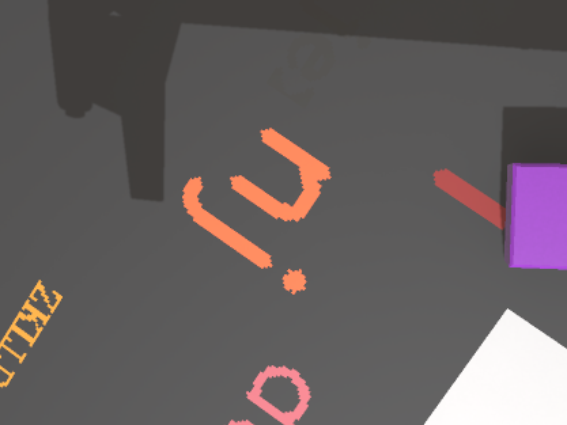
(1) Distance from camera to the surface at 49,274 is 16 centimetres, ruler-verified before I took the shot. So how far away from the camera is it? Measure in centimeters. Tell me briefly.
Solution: I'll go with the given 16 centimetres.
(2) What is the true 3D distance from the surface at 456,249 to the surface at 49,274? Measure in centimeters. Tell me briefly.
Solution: I get 7.8 centimetres.
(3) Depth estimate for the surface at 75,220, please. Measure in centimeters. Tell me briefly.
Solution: It's 15.9 centimetres away.
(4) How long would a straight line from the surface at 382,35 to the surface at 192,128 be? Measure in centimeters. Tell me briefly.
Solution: 3.9 centimetres
